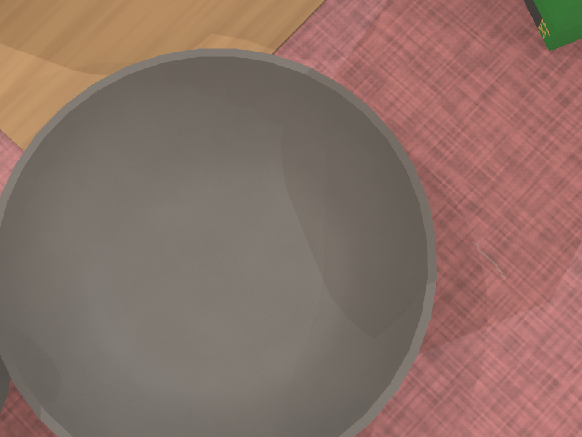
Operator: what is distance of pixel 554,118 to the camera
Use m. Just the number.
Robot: 0.372
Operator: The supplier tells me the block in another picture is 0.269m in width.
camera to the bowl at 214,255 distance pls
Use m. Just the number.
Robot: 0.358
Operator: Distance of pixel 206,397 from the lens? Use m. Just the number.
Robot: 0.343
